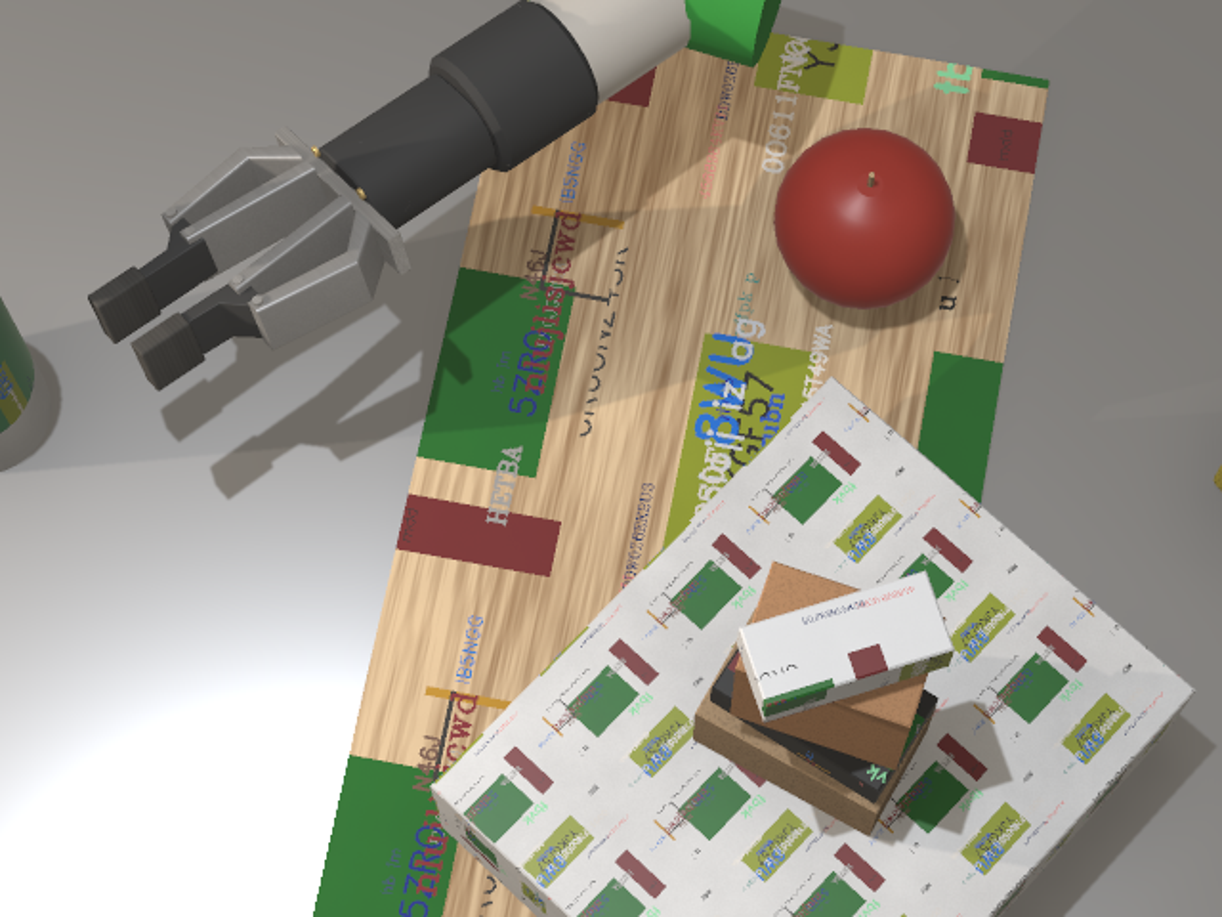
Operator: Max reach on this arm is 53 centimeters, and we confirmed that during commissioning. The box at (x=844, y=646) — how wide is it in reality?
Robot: 3.3 centimeters
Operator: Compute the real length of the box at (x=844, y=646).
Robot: 7.1 centimeters
